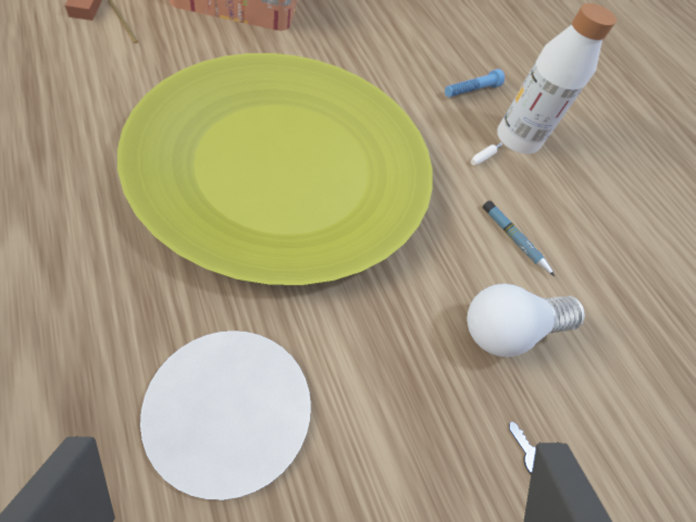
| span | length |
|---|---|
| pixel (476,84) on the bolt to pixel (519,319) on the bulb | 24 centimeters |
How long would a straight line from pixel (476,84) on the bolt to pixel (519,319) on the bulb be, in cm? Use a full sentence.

Taking depth into account, pixel (476,84) on the bolt and pixel (519,319) on the bulb are 24 cm apart.

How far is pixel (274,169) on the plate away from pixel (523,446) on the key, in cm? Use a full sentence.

The 3D distance between pixel (274,169) on the plate and pixel (523,446) on the key comes to 23 cm.

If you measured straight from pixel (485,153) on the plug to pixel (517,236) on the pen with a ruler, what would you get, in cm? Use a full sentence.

The straight-line distance between pixel (485,153) on the plug and pixel (517,236) on the pen is 7.7 cm.

